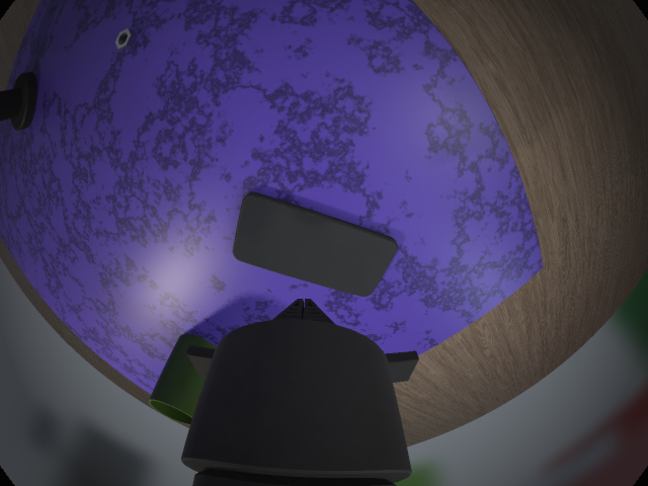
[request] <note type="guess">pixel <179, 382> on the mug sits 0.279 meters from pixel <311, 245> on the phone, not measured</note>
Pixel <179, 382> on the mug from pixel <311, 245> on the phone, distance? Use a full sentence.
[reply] Measured in 3D, the distance from pixel <179, 382> on the mug to pixel <311, 245> on the phone is 0.234 meters.
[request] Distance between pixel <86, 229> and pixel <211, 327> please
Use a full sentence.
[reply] From pixel <86, 229> to pixel <211, 327> it is 0.223 meters.
